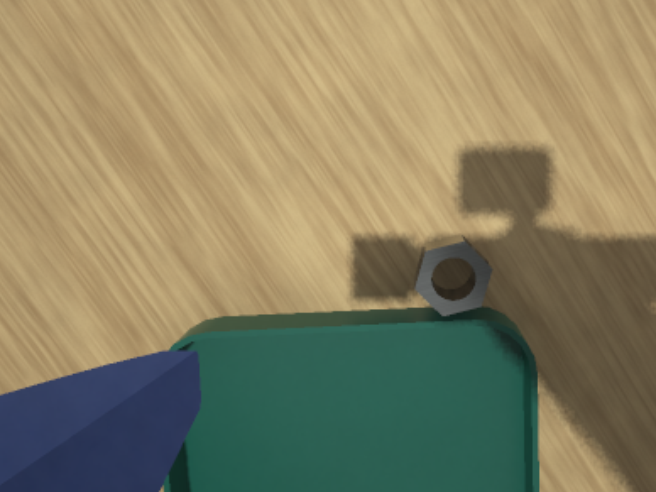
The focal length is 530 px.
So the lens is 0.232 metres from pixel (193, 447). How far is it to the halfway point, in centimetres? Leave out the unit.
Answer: 11.6
